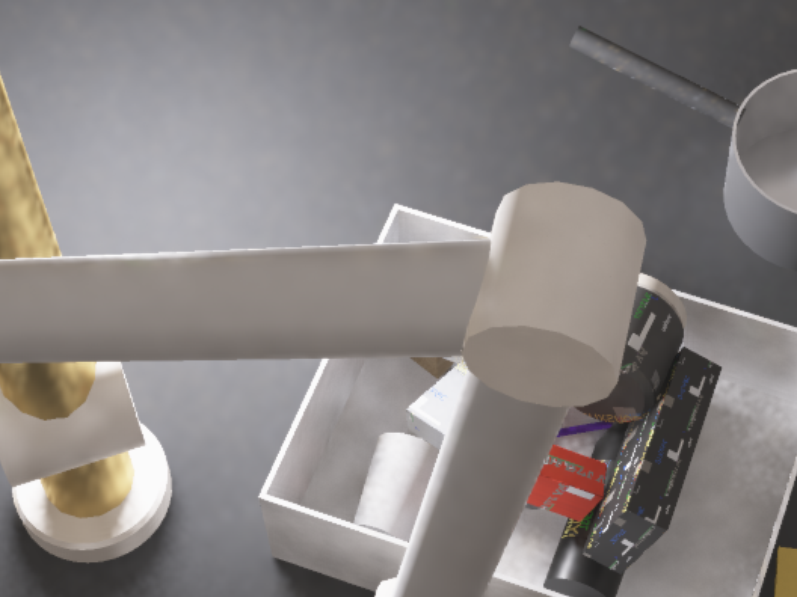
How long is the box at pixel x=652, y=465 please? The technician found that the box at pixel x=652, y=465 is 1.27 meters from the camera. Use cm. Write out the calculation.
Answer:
Distance = 127.0 cm (as stated)
Edge pixels: (614, 569), (694, 351)
Size in pixels = √((694 − 614)² + (569 − 351)²) = 232 px
Focal length ≈ 1940 px
True size = distance × size in pixels / focal length = 127.0 × 232 / 1940 = 15.2 cm
